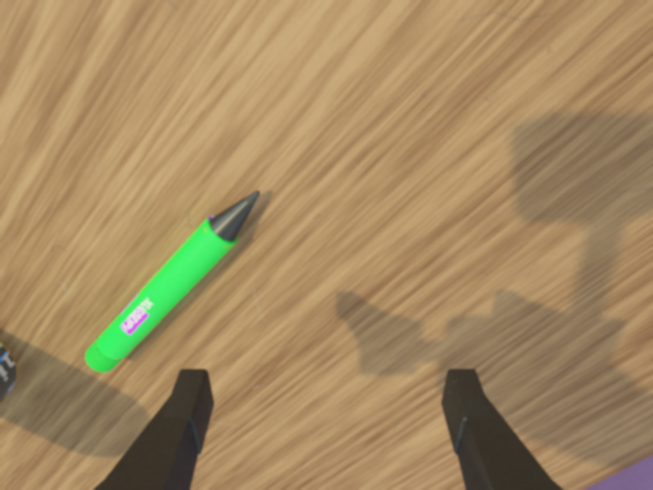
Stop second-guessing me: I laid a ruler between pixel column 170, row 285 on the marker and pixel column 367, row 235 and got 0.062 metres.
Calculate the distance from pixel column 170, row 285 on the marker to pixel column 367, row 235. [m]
0.062 metres
